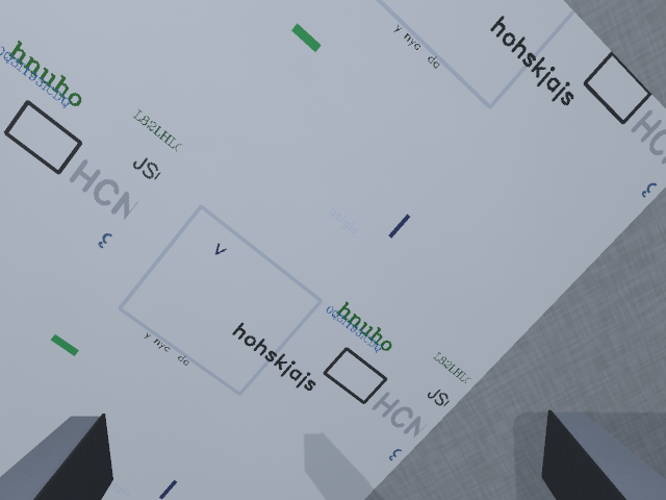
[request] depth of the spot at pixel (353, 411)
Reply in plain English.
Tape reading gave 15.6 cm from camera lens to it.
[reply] 15.6 cm.
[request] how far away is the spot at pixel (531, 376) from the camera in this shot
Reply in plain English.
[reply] That's 15.8 cm.
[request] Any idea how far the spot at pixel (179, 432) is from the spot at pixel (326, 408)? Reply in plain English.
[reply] 4.7 cm
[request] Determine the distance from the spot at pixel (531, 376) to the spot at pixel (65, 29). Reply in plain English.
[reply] 16.9 cm
